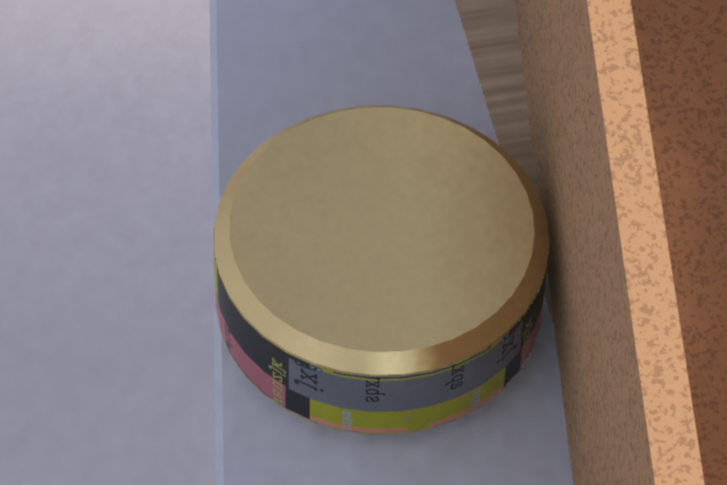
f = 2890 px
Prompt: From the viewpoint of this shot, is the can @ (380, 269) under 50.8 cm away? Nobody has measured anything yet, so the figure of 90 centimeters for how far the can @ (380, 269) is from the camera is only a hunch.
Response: no

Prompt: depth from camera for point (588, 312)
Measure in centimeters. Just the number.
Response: 68.2

